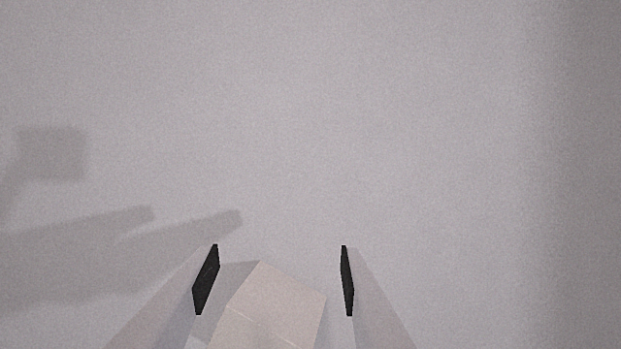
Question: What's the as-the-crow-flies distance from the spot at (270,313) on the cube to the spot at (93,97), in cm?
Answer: The Euclidean distance from the spot at (270,313) on the cube to the spot at (93,97) measures 19.2 cm.

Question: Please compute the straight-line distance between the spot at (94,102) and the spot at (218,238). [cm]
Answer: The Euclidean distance from the spot at (94,102) to the spot at (218,238) measures 13.1 cm.

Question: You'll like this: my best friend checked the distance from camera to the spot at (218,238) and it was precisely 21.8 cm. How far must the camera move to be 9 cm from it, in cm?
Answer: That comes to 12.8 cm.

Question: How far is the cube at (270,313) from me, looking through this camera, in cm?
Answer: The distance between the lens and the cube at (270,313) is 17.3 cm.

